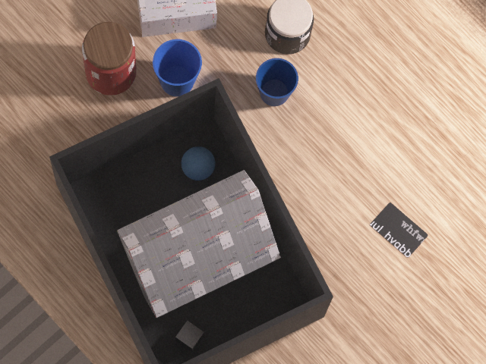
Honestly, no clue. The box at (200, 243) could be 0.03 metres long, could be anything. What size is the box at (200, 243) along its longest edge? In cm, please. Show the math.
Depth: about 266.2 cm
Edges: (135, 274), (265, 212)
Size in pixels = sqrt((265 - 135)^2 + (274 - 212)^2) = 144 px
Focal length: about 1730 px
Physical size = depth * size in pixels / focal length = 266.2 * 144 / 1730 = 22.2 cm
